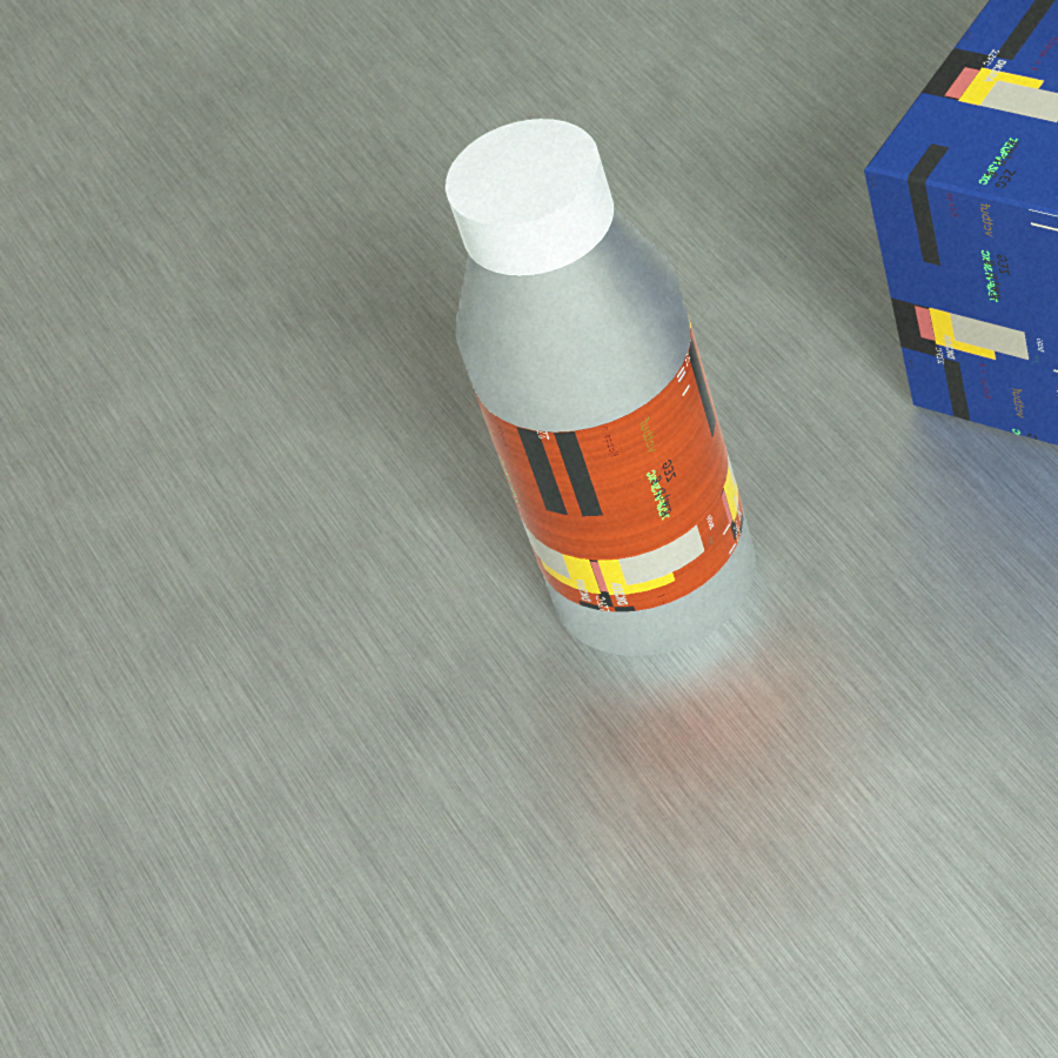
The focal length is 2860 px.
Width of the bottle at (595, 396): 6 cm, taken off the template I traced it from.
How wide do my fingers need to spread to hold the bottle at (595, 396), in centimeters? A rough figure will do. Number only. 6
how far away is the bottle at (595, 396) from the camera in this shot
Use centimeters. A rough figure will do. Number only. 75
